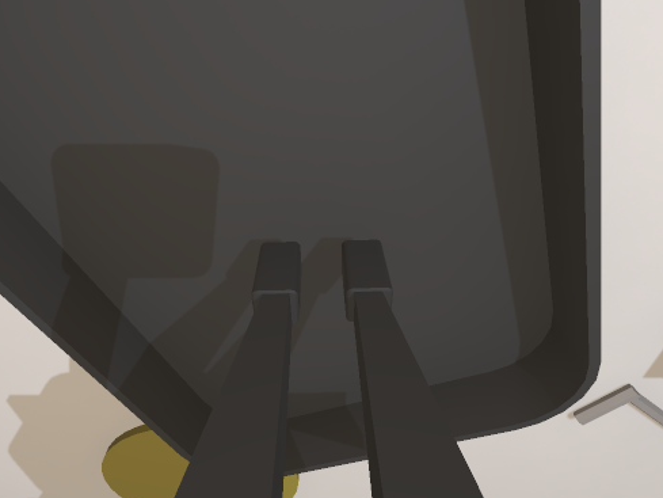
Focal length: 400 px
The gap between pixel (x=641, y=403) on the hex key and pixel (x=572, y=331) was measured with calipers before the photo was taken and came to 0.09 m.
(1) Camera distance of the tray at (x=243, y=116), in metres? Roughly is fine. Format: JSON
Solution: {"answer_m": 0.11}
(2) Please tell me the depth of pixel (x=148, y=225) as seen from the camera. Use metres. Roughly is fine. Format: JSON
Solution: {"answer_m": 0.13}
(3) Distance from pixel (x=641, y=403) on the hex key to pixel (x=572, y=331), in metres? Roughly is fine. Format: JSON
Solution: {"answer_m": 0.09}
